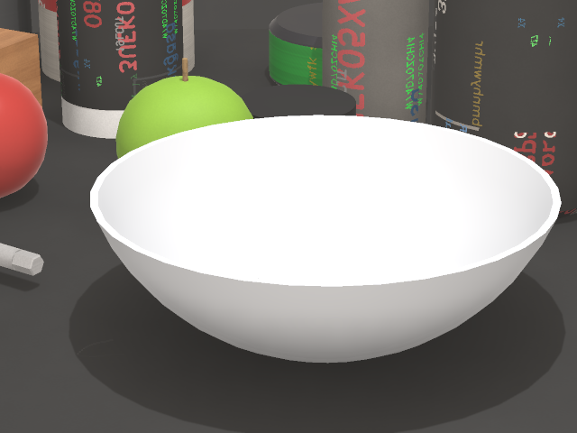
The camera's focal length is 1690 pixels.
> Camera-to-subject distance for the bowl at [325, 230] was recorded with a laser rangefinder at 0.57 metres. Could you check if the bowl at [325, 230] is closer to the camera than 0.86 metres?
Yes.
